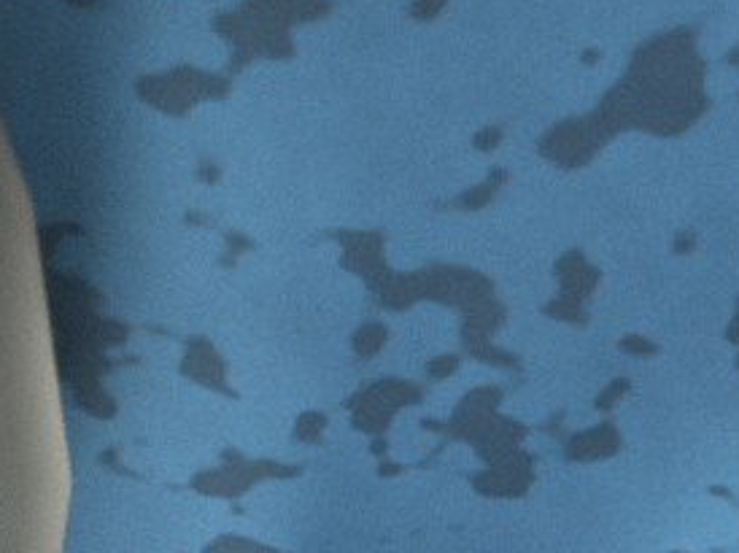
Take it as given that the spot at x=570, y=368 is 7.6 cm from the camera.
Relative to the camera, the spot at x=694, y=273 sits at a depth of 7.1 cm.
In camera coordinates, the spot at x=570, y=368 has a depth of 7.6 cm.
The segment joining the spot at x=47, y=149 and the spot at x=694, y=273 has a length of 3.3 cm.
